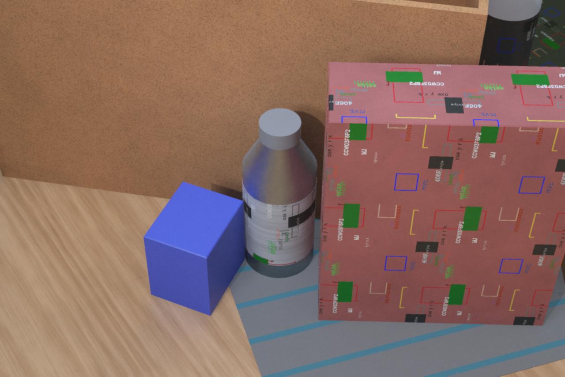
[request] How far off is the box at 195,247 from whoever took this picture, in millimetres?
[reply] 745 mm.
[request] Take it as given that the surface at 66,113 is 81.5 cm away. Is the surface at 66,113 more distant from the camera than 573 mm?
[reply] Yep.
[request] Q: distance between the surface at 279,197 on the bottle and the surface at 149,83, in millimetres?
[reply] 134 mm.
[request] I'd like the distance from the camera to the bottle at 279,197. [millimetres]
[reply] 742 mm.
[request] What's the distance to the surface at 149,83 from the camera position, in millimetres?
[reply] 777 mm.
